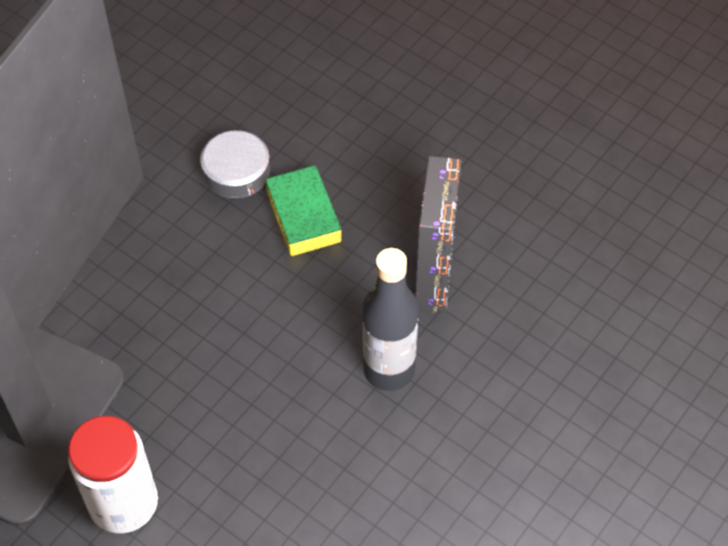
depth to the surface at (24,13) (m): 1.96
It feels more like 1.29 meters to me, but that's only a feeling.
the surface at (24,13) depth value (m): 1.96
